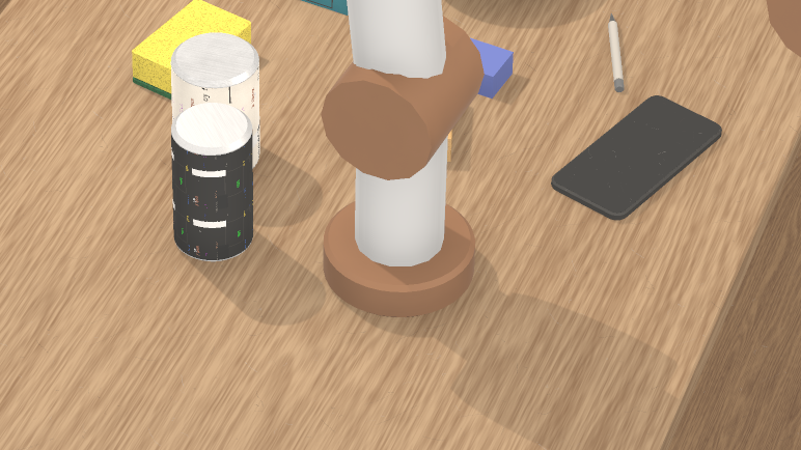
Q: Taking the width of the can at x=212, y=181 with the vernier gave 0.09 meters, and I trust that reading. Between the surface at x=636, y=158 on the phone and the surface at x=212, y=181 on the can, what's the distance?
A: 0.54 meters.
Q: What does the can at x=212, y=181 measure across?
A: 0.09 meters.
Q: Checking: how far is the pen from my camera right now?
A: 4.16 meters.
